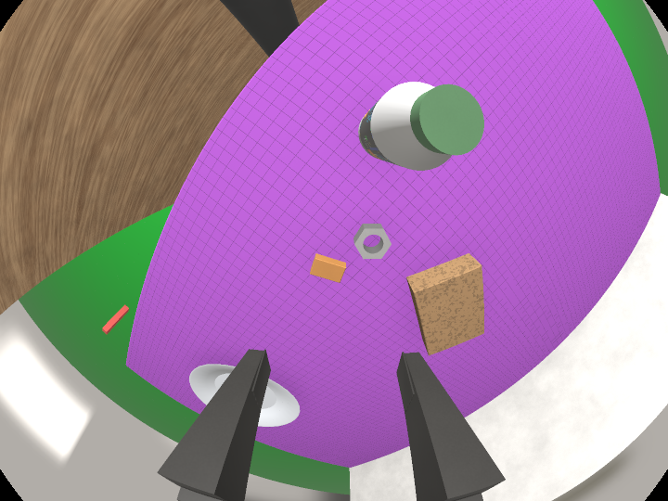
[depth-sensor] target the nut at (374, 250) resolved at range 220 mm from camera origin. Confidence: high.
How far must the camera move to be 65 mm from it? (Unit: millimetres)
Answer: 155 mm
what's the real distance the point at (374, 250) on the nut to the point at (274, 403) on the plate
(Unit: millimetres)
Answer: about 295 mm
